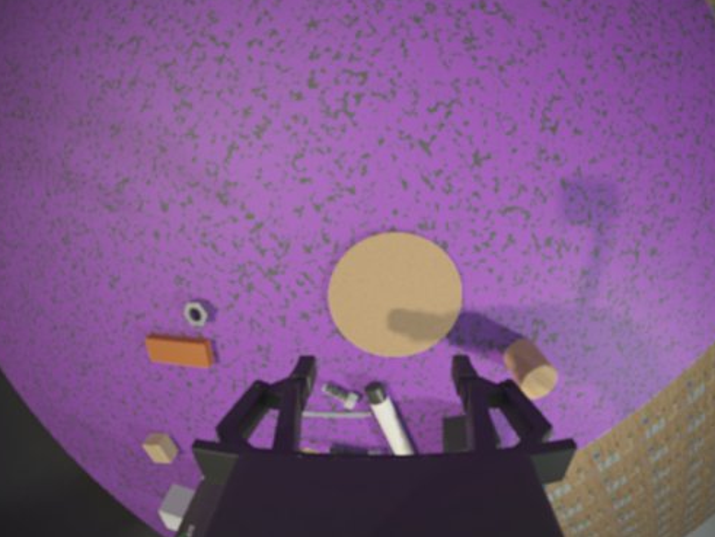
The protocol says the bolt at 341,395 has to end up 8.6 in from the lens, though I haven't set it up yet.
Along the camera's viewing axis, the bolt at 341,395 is 10.8 in out.
